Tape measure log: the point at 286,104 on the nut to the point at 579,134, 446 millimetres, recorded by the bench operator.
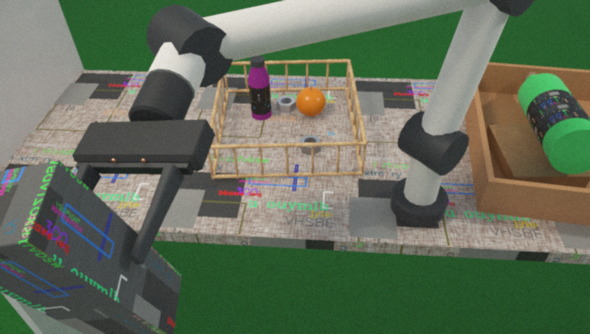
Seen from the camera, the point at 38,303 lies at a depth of 285 millimetres.
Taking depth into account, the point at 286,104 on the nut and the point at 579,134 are 446 millimetres apart.
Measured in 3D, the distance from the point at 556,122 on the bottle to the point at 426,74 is 1524 millimetres.
